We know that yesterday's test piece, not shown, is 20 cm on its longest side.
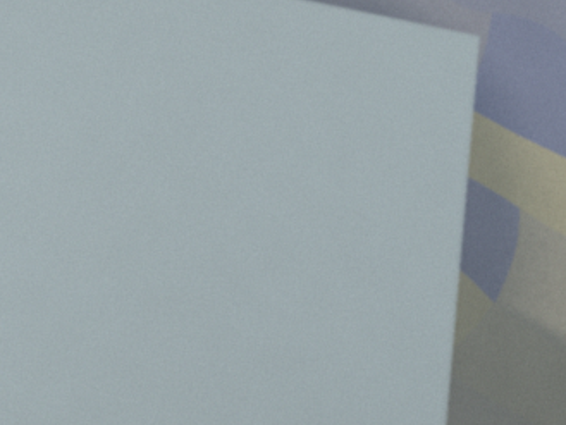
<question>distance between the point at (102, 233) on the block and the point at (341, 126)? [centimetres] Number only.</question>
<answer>2.4</answer>
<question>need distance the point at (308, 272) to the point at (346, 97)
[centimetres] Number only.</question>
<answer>1.7</answer>
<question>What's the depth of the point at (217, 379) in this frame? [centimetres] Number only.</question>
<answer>7.6</answer>
